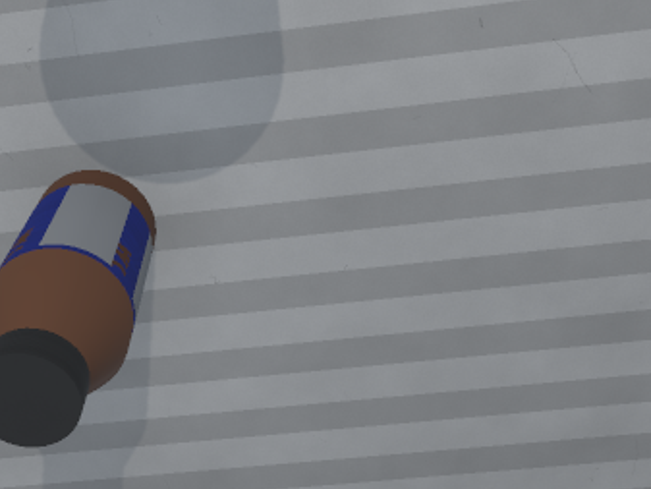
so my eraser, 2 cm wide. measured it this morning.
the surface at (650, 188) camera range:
33.2 cm
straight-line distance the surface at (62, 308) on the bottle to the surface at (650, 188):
21.8 cm
